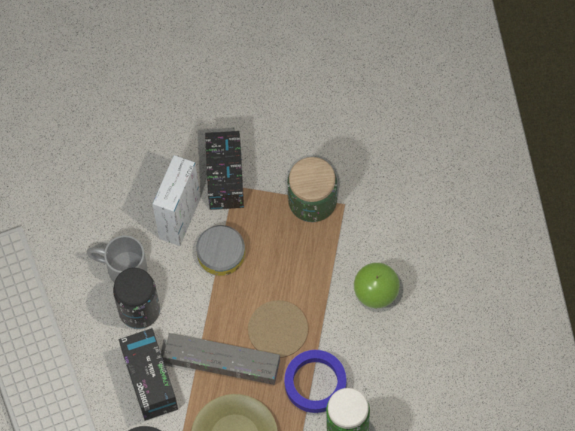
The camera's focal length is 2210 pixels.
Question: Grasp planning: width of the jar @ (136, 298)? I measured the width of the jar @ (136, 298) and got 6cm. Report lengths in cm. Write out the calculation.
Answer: Actual size = 6.0 cm (from the question)
There's nothing to calculate: the width is 6.0 cm.
